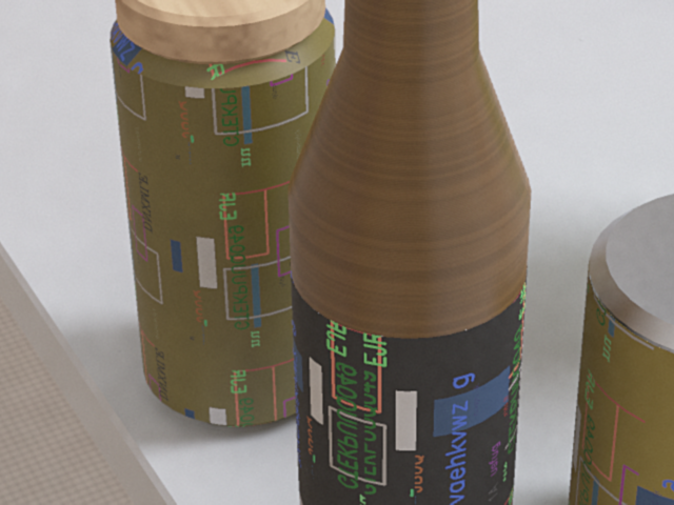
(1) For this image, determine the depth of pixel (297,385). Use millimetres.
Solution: 468 millimetres
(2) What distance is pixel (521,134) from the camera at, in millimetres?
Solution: 717 millimetres
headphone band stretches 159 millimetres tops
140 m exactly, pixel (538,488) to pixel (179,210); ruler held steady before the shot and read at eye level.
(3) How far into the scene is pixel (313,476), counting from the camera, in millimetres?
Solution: 475 millimetres
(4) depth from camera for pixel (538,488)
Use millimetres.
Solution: 552 millimetres
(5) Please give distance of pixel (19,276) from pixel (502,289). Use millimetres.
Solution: 264 millimetres
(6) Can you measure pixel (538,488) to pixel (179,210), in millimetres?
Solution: I think there's been a mix-up: it looks like 141 millimetres, not 140 m.
